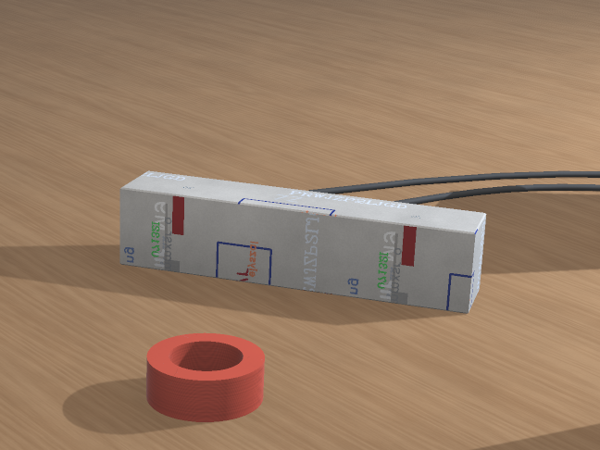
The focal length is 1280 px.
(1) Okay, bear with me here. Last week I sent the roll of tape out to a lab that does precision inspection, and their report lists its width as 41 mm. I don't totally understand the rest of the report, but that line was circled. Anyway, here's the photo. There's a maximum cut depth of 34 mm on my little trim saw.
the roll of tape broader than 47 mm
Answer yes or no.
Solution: No
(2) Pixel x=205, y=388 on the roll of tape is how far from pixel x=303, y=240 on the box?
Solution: 138 mm
